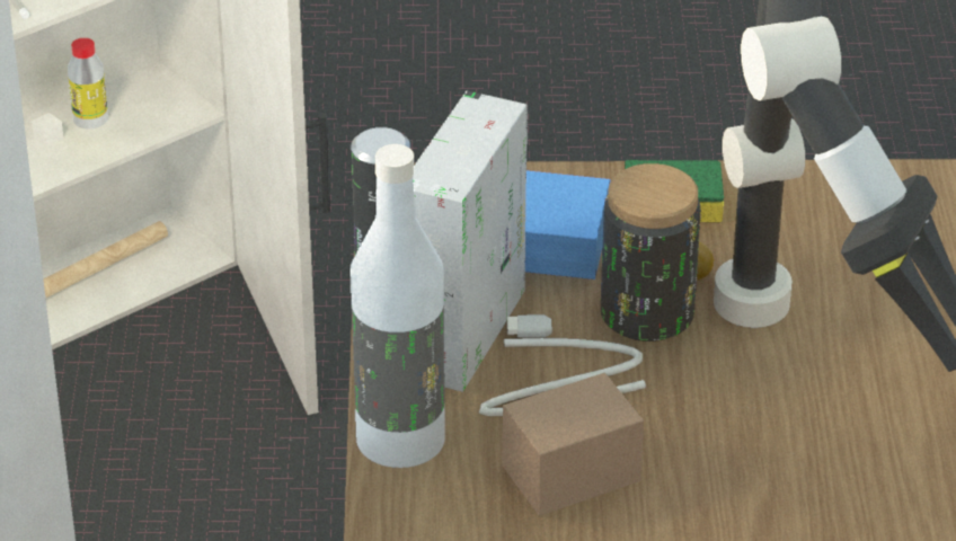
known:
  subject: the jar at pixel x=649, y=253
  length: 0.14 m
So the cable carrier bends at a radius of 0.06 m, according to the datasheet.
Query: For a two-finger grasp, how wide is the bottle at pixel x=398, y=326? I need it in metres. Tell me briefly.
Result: 0.07 m
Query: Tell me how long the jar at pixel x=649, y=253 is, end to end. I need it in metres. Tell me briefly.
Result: 0.14 m.
